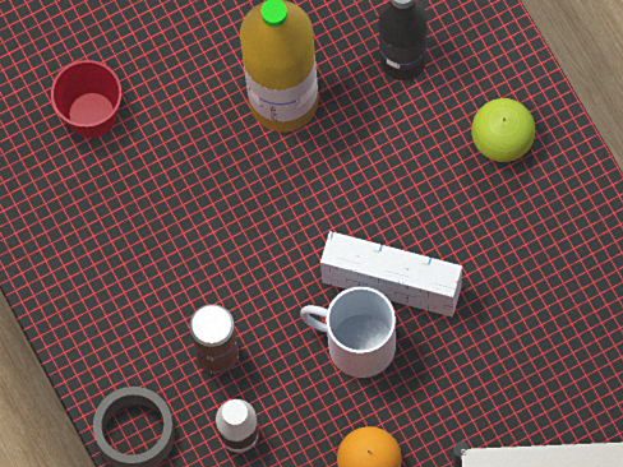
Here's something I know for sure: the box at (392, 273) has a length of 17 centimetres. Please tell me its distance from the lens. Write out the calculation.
Actual span ≈ 17.0 cm (given)
Endpoints: (323, 256), (459, 292)
Span in the image = sqrt((459 - 323)^2 + (292 - 256)^2) = 141 px
Focal length ≈ 3670 px
Depth = focal length * actual span / span in the image = 3670 * 17.0 / 141 = 442.5 cm
